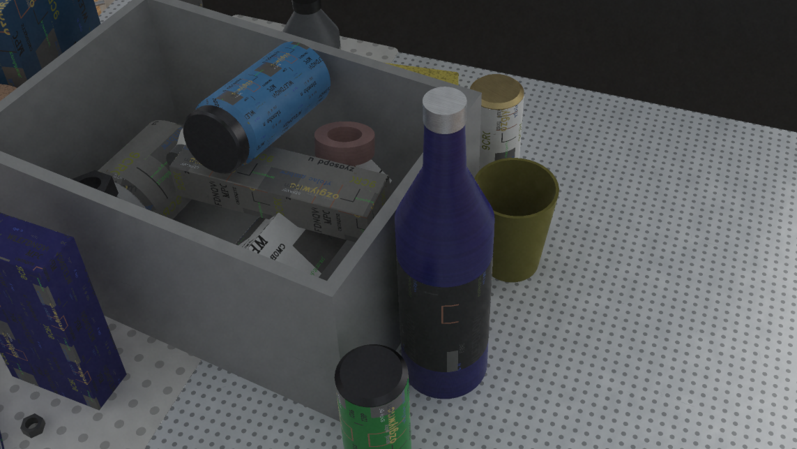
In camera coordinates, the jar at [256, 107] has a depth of 81.5 cm.
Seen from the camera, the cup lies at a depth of 92.5 cm.
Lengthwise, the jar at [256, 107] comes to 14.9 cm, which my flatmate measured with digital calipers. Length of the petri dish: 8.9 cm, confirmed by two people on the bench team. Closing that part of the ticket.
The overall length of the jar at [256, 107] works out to 14.9 cm.
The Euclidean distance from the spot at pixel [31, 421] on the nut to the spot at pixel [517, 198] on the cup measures 46.9 cm.
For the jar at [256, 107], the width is 6.3 cm.
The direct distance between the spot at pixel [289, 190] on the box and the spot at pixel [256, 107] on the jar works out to 7.5 cm.
